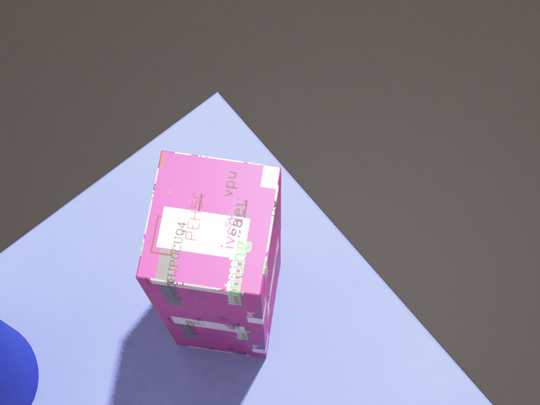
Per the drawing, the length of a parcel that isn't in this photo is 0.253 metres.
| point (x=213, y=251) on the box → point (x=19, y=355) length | 0.223 metres |
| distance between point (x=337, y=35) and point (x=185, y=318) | 1.068 metres |
